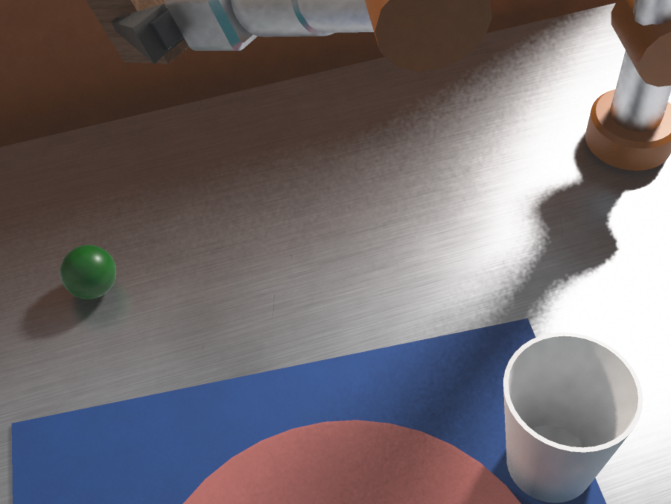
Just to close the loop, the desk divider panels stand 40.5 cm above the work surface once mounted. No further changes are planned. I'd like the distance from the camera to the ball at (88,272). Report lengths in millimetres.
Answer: Roughly 749 millimeters
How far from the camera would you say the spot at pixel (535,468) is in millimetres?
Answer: Roughly 618 millimeters
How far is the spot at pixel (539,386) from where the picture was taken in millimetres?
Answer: Roughly 658 millimeters
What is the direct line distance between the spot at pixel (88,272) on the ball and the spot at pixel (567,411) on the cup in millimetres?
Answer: Roughly 371 millimeters
